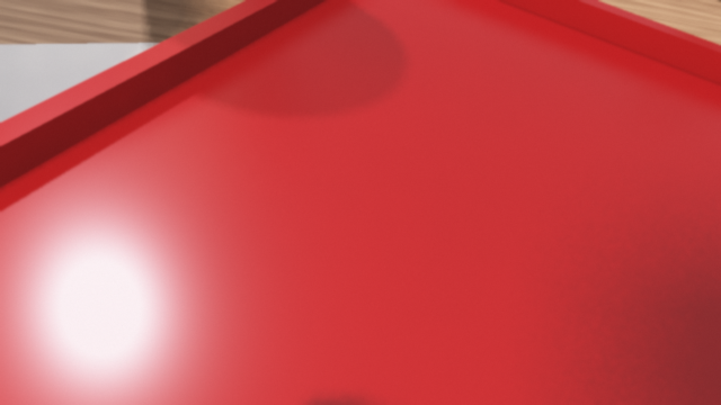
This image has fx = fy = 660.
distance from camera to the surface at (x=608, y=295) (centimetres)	14.6
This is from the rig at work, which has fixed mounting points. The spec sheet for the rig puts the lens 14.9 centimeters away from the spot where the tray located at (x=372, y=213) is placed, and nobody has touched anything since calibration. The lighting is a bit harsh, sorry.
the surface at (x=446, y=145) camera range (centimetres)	17.3
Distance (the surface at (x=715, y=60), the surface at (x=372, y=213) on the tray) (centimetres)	14.7
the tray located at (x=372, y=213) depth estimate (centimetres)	14.9
